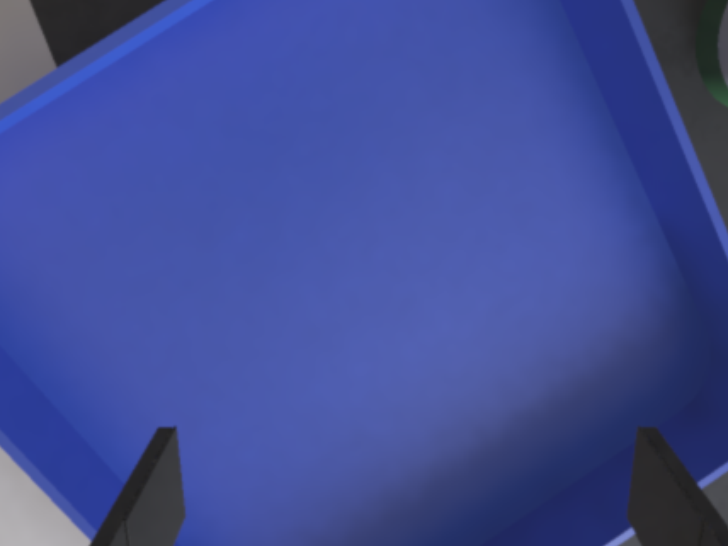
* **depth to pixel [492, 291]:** 12.6 inches
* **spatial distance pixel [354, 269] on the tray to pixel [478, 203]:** 2.4 inches
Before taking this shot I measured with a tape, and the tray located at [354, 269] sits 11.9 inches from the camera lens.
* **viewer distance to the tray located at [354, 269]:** 11.9 inches
